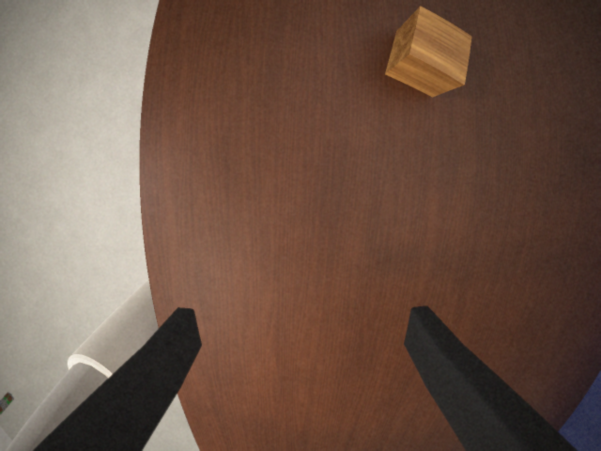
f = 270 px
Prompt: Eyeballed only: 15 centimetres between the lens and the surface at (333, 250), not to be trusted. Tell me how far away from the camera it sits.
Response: 20.1 centimetres

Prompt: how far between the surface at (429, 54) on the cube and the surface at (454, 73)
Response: 2.1 centimetres

